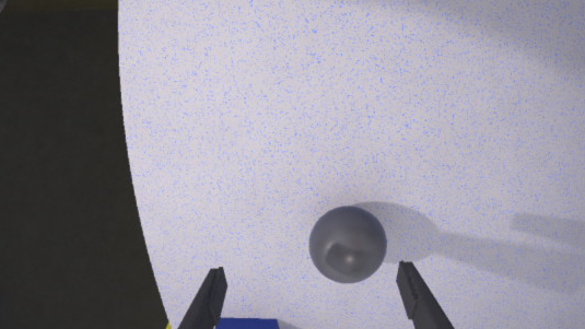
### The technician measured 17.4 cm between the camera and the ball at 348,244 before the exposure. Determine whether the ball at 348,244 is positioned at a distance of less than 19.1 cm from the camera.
yes

